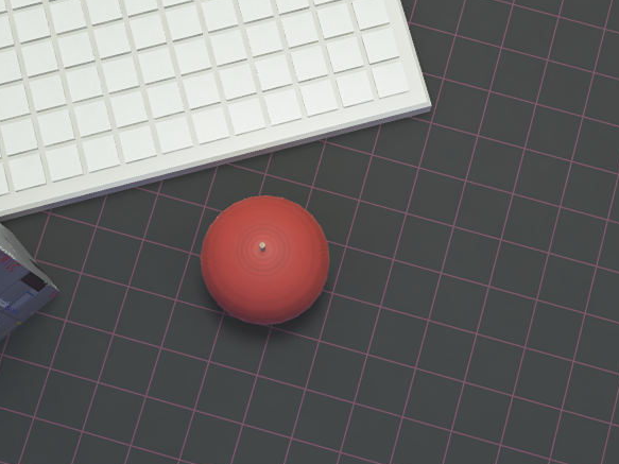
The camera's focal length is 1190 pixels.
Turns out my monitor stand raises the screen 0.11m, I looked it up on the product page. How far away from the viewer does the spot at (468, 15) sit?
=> 0.635m or so.
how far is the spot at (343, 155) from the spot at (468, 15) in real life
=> Around 0.102m.
